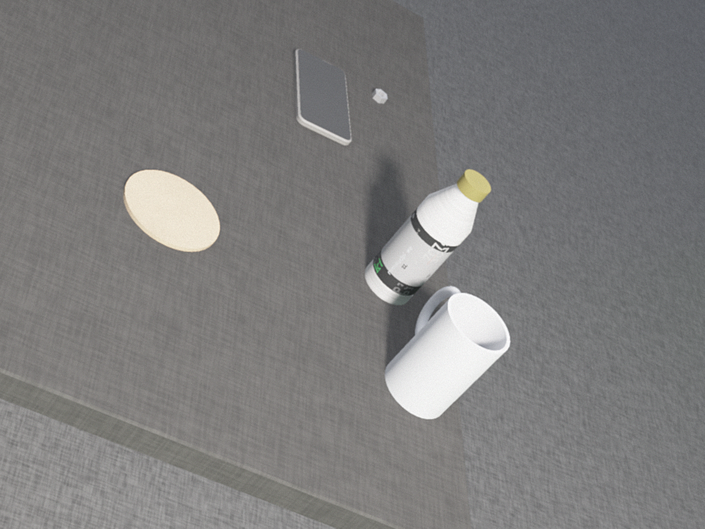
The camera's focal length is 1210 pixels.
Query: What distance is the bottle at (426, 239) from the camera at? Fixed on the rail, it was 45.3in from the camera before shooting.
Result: 45.3in
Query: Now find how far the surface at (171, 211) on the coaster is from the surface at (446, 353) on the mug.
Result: roughly 11in
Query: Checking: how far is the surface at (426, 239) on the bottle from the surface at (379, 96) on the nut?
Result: roughly 14.2in
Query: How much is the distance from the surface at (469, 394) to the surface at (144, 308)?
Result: roughly 55.7in
